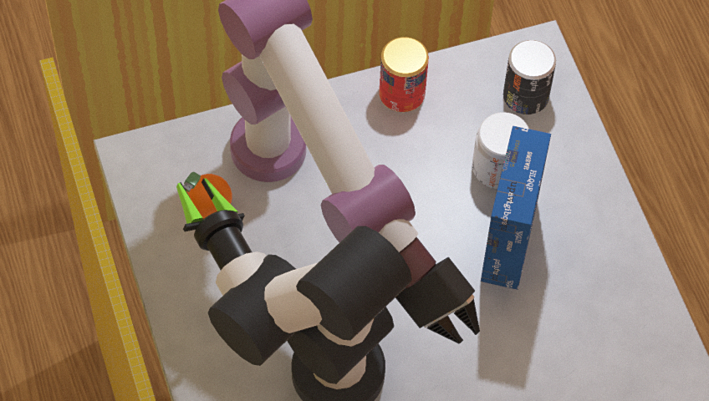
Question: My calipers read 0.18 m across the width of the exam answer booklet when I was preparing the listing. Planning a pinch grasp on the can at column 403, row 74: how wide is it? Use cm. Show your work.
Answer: Distance from the camera ≈ 306.3 cm
Edge pixels: (380, 72), (427, 76)
Size in the image = √((427 - 380)² + (76 - 72)²) = 47 px
Focal length ≈ 1970 px
Real size = distance from the camera · size in the image / focal length = 306.3 · 47 / 1970 = 7.3 cm
